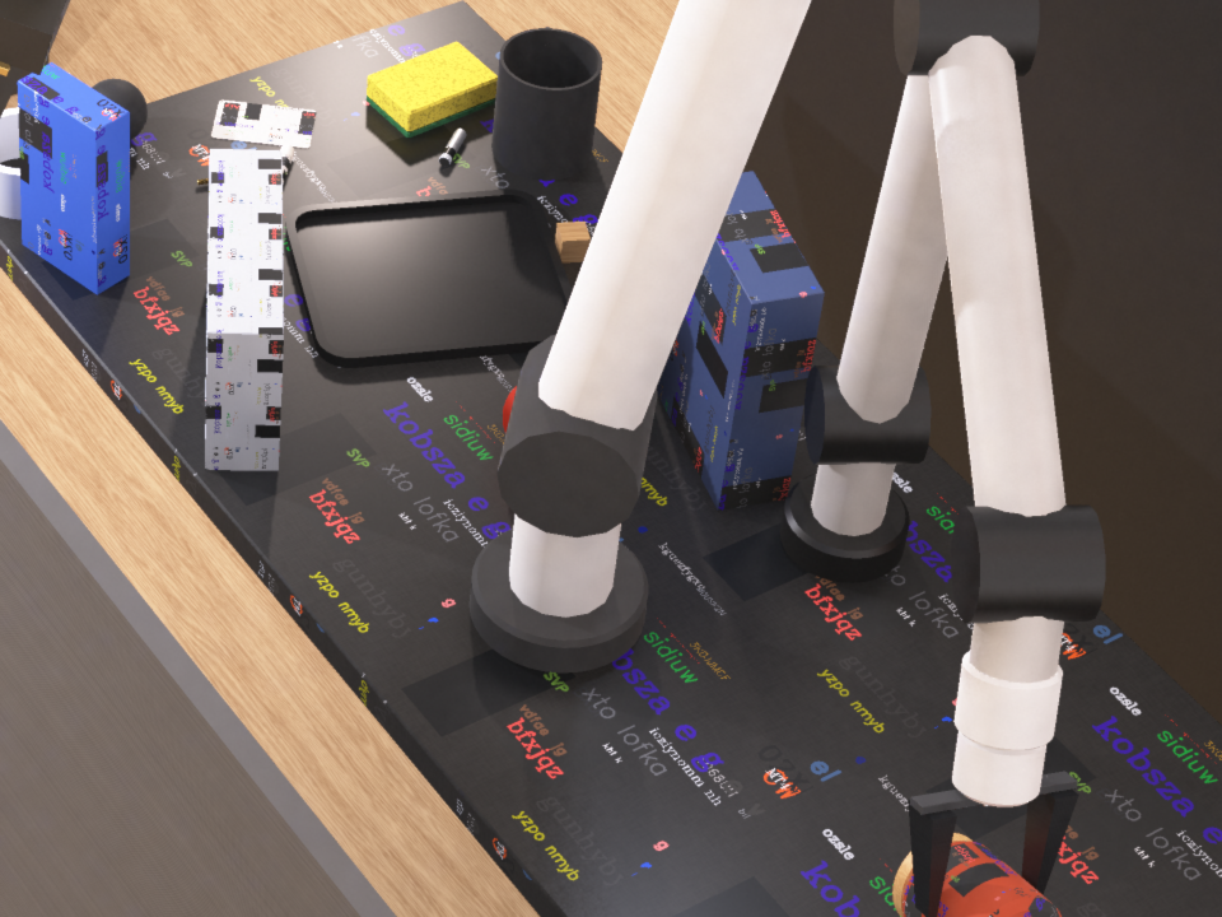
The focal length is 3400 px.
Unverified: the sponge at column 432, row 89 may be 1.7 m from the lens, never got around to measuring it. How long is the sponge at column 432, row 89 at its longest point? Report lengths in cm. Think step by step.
Distance: about 301.3 cm
Endpoints: (379, 110), (486, 67)
Span in pixels = sqrt((486 - 379)^2 + (110 - 67)^2) = 115 px
True span = distance * span in pixels / focal length = 301.3 * 115 / 3400 = 10.2 cm
